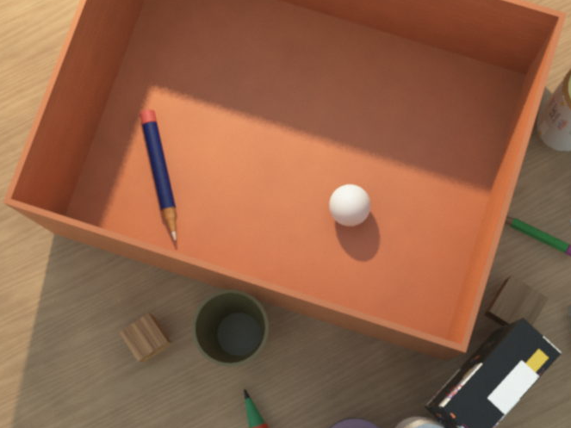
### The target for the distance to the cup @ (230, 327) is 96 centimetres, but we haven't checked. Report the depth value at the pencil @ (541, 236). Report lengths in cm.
105.6 centimeters.

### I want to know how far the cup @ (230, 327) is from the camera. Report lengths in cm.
105.9 centimeters.

